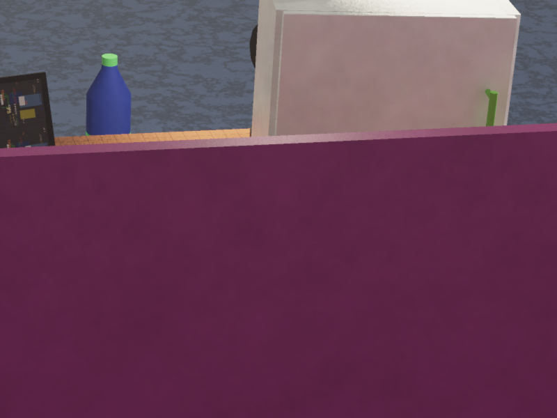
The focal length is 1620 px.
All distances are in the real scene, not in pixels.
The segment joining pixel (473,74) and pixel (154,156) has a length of 0.84 meters.
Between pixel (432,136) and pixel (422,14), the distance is 0.67 meters.
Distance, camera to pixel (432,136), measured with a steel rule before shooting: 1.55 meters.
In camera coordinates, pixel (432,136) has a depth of 1.55 meters.
